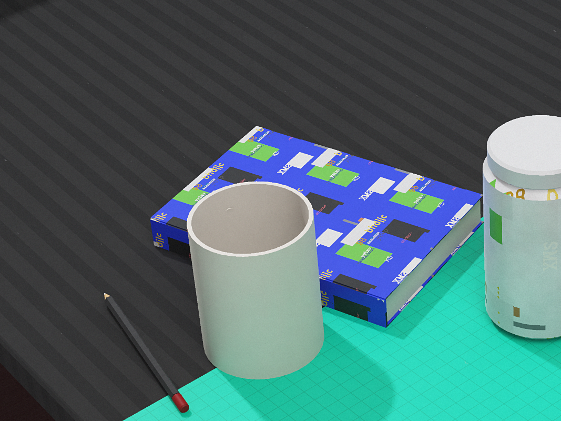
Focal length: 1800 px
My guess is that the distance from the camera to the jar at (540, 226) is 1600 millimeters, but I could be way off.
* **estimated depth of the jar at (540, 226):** 1190 millimeters.
